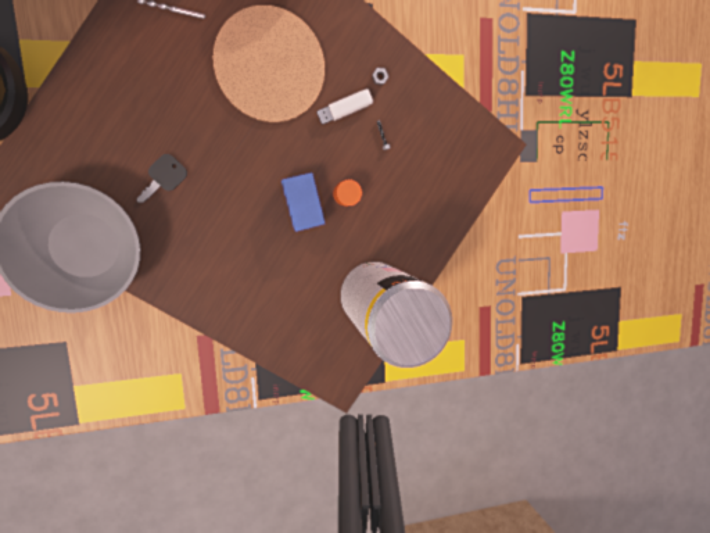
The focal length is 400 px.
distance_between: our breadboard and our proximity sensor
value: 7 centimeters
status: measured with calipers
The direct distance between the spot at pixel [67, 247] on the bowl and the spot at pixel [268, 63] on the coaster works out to 24 centimeters.
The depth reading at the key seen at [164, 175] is 35 centimeters.
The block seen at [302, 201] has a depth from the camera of 36 centimeters.
